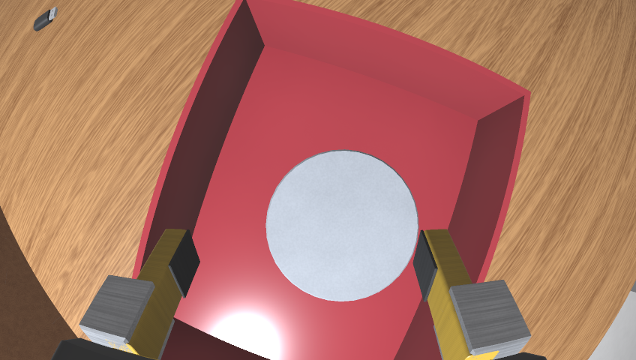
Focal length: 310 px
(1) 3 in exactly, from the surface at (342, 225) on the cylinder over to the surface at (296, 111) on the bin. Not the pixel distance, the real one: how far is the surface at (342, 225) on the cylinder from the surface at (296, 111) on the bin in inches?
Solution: 3 in
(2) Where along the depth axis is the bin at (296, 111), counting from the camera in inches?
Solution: 5.5 in
